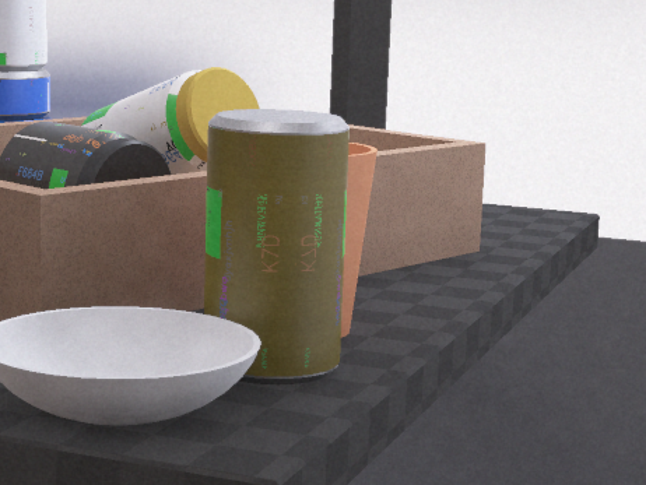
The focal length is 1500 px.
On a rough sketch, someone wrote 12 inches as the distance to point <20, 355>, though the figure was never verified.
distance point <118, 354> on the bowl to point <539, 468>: 87 inches.
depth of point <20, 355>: 26 inches.
